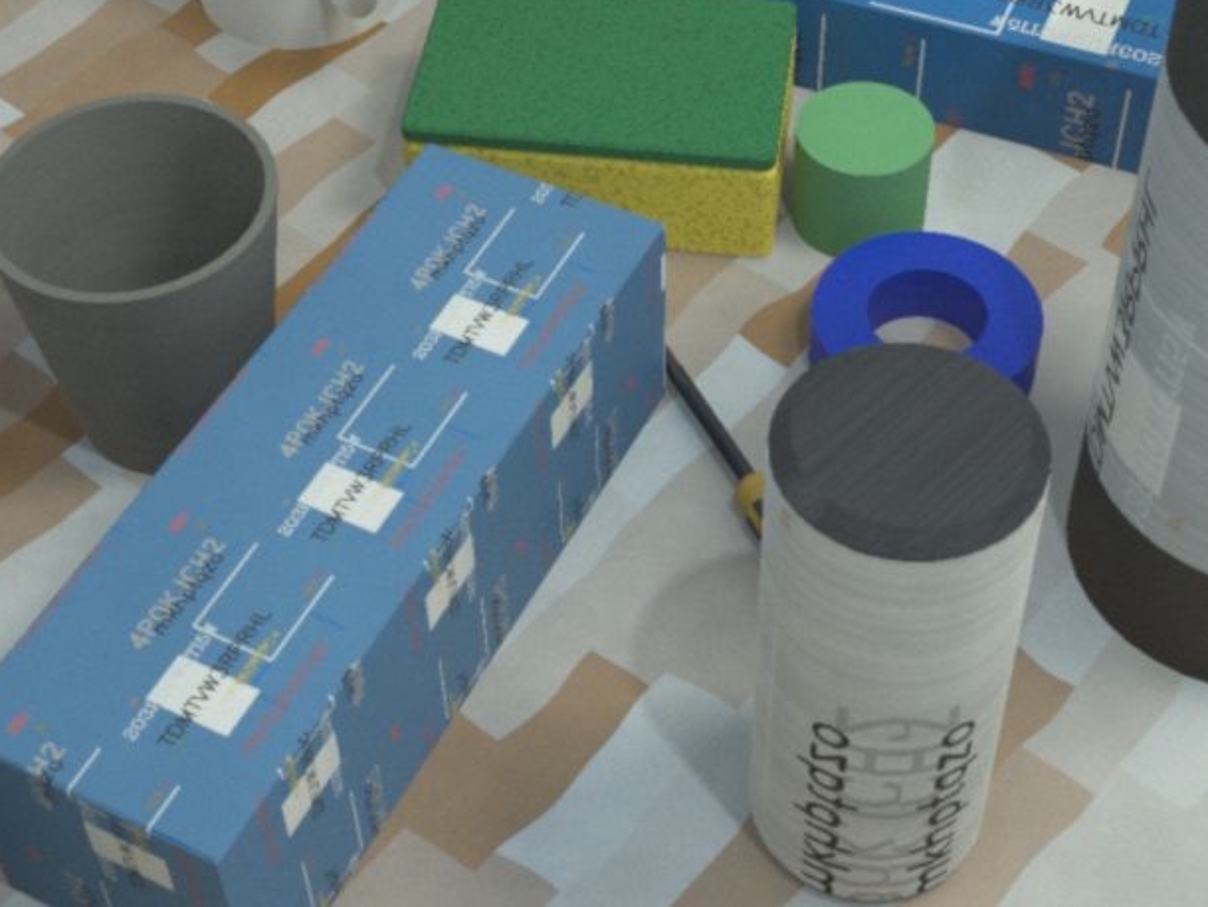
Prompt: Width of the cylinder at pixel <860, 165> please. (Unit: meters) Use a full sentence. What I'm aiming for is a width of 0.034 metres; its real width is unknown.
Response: The width across the cylinder at pixel <860, 165> works out to 0.037 metres.

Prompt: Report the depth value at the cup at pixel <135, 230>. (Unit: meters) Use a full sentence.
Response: Seen from the camera, the cup at pixel <135, 230> lies at a depth of 0.599 metres.

